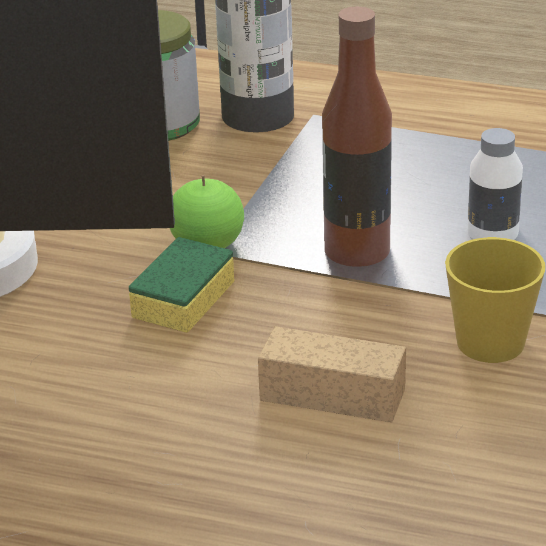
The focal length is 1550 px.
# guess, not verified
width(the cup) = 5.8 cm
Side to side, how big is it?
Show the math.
Distance ≈ 124.6 cm
Edges: (448, 287), (533, 310)
Size in pixels = √((533 − 448)² + (310 − 287)²) = 88 px
Actual size = distance × size in pixels / focal length = 124.6 × 88 / 1550 = 7.1 cm
